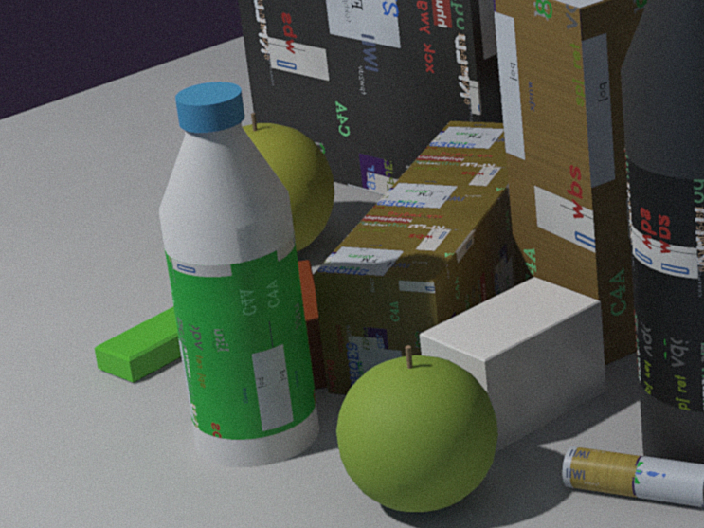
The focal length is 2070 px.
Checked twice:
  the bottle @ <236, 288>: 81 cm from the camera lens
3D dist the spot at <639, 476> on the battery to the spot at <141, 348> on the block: 25.1 cm.
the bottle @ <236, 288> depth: 81 cm.
